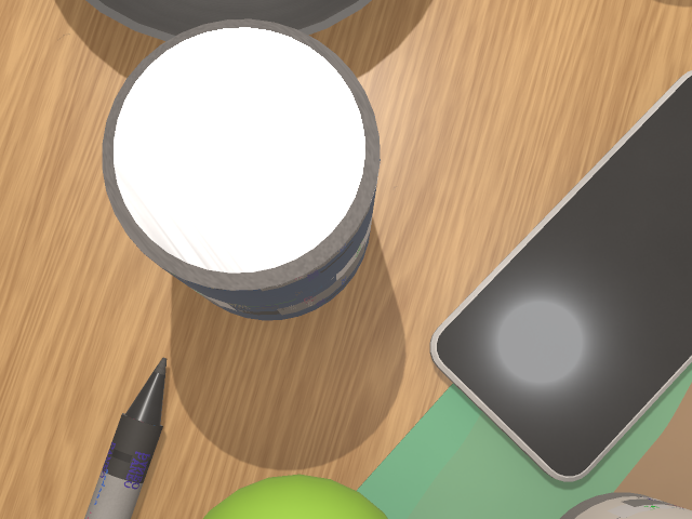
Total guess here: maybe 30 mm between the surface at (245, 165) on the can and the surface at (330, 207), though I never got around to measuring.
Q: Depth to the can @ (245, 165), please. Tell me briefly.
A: About 250 mm from the camera.
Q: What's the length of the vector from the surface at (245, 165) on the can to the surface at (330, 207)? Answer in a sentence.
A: I'd say 25 mm.
